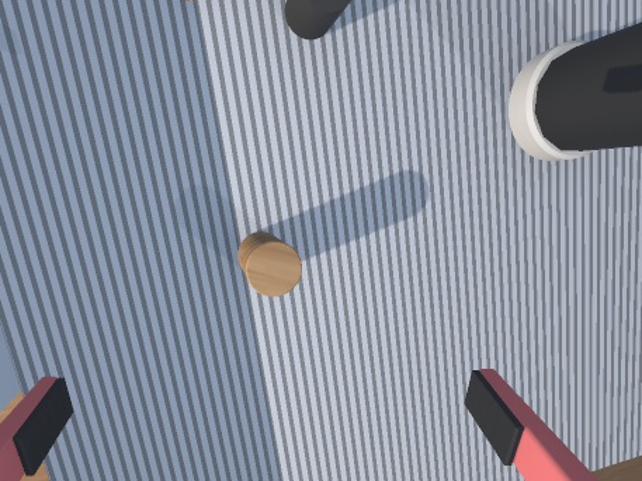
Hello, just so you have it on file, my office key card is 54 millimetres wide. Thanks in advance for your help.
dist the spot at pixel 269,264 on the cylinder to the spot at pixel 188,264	78 millimetres.
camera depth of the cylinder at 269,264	227 millimetres.
